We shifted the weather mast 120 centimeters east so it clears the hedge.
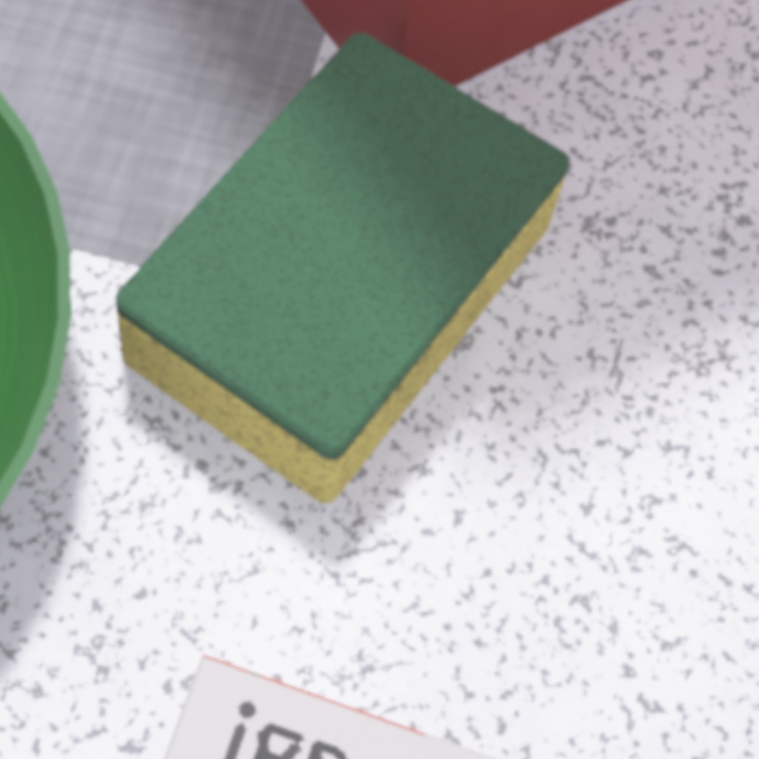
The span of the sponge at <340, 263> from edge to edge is 6.8 centimeters.
